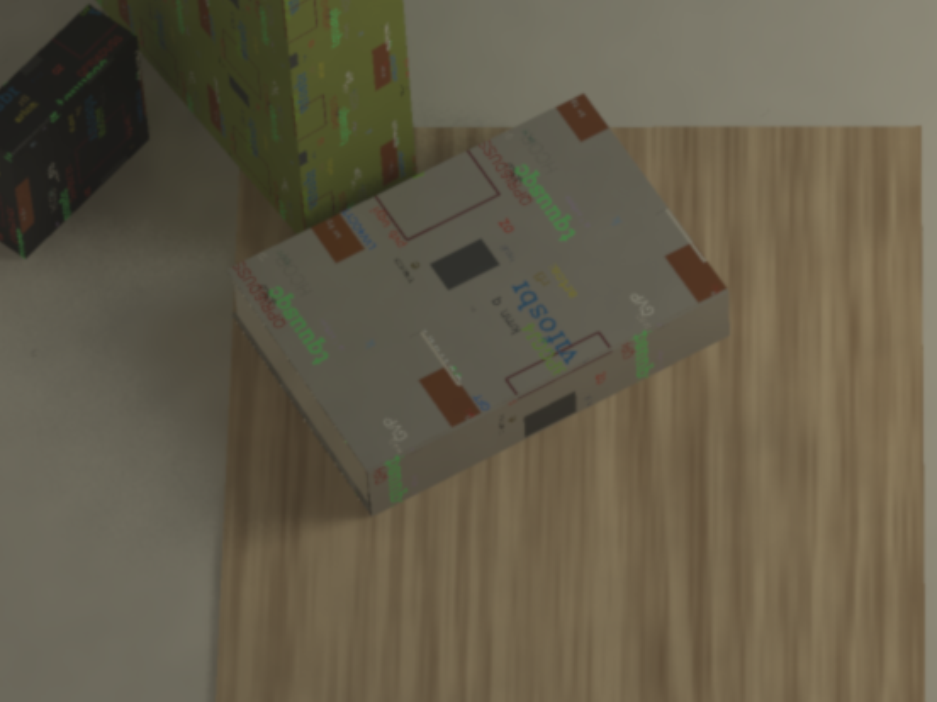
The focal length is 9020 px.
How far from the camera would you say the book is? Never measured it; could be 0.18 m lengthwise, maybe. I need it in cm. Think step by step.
True span ≈ 17.7 cm
Opposite edges: (291, 397), (666, 207)
Apparent span = √((666 - 291)² + (397 - 207)²) = 420 px
Depth = focal length × true span / apparent span = 9020 × 17.7 / 420 = 380.1 cm
